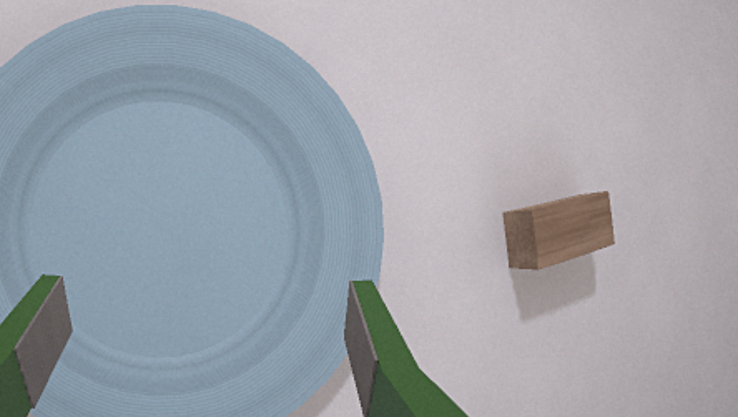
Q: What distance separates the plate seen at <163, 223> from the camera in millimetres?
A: 217
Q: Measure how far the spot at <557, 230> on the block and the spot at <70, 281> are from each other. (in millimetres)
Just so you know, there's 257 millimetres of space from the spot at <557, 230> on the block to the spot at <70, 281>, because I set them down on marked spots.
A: 257
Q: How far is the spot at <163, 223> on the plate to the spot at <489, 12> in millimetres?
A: 235
